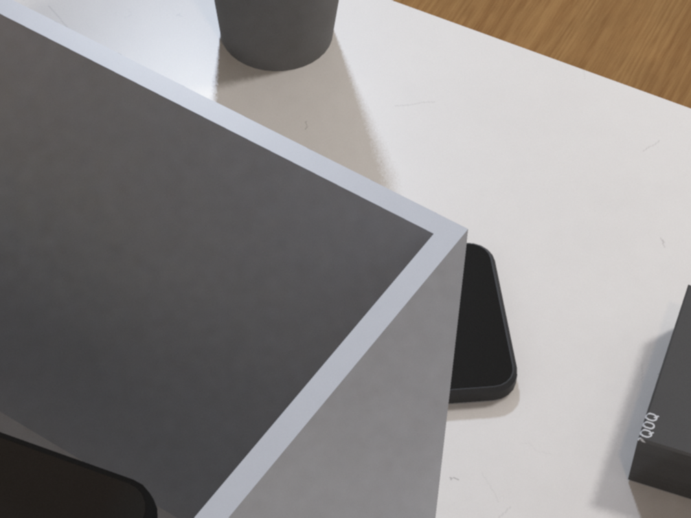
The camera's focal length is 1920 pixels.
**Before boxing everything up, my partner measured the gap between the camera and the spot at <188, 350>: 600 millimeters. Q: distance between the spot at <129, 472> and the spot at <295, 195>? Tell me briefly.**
It comes to 205 millimeters.

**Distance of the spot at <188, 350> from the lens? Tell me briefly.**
It's 600 millimeters, as stated.

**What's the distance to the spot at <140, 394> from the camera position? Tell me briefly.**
638 millimeters from the camera.

